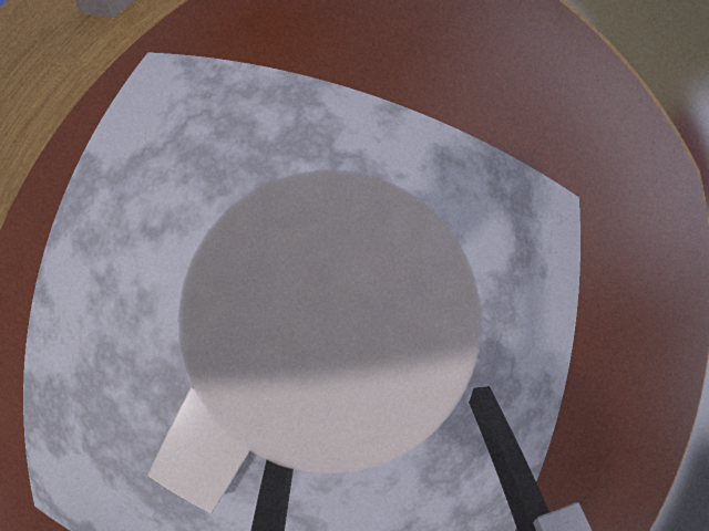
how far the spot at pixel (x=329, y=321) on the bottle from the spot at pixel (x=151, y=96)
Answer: Just about 25.4 centimetres.
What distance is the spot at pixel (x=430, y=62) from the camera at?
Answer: Somewhere near 23.3 centimetres.
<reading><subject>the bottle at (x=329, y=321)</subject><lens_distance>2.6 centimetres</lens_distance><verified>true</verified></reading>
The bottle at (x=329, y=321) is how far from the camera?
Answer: 2.6 centimetres, going by the figure you gave.
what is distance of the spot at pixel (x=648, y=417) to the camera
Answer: It's 23.6 centimetres away.
